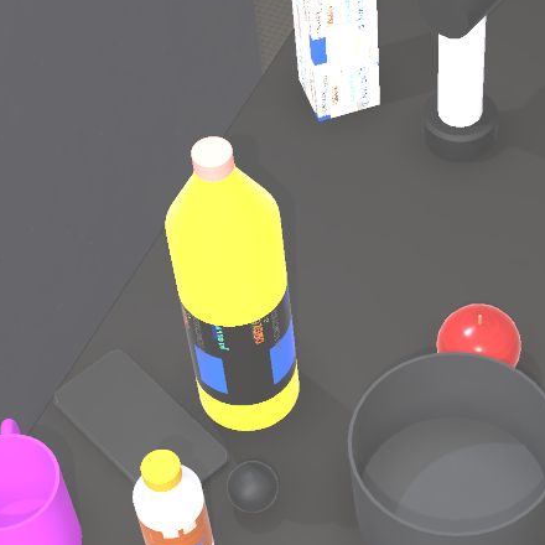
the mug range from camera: 1.33 m
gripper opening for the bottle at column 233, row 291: 0.09 m
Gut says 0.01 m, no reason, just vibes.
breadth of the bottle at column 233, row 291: 0.09 m
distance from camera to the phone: 1.38 m
